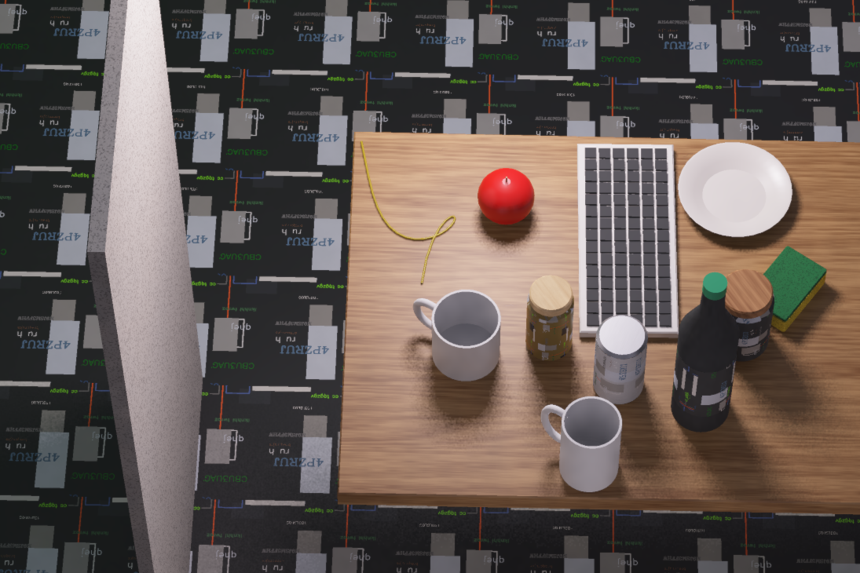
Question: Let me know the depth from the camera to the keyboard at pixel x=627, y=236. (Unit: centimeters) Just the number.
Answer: 461

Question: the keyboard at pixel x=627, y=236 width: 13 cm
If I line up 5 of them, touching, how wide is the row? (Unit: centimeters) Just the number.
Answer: 65

